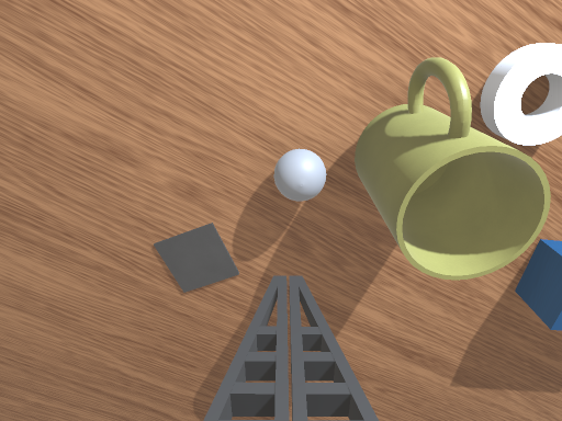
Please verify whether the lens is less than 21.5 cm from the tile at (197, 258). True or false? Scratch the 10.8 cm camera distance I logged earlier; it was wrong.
False
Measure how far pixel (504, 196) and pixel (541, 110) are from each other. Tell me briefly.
They're about 10.4 cm apart.
